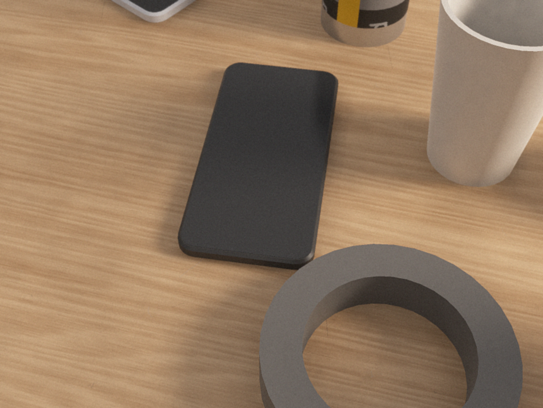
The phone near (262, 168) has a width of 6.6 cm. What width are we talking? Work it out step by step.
Physical size = 6.6 cm (as stated)
So the width is 6.6 cm.
